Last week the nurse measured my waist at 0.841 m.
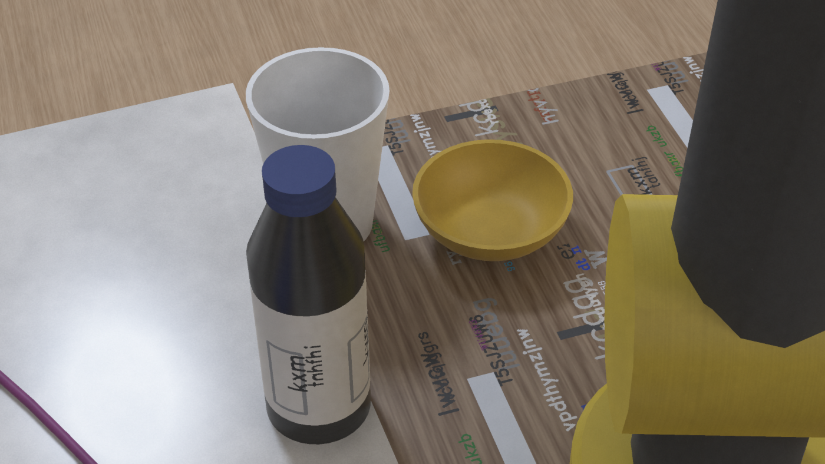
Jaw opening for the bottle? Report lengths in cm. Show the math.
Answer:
Distance from the camera: about 59.9 cm
Endpoints: (252, 301), (366, 287)
Span in the image = sqrt((366 - 252)^2 + (301 - 287)^2) = 115 px
Focal length: about 1380 px
Actual span = distance from the camera * span in the image / focal length = 59.9 * 115 / 1380 = 5.0 cm
